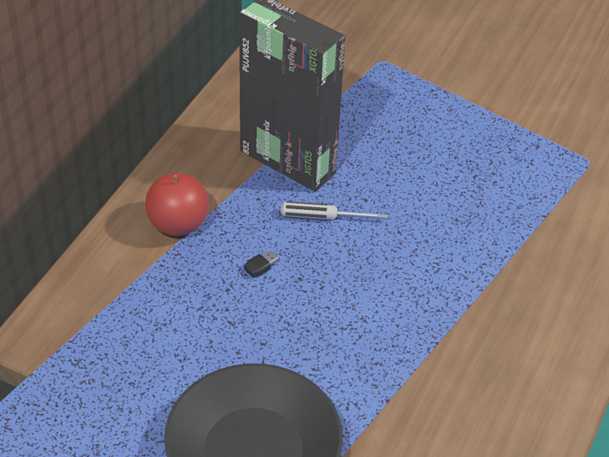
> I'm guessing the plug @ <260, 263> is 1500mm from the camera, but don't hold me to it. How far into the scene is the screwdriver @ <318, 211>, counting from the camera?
1266mm
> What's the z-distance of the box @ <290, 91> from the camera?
1231mm
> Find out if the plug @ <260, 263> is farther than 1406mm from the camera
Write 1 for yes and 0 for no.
0
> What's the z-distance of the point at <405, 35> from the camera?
1479mm
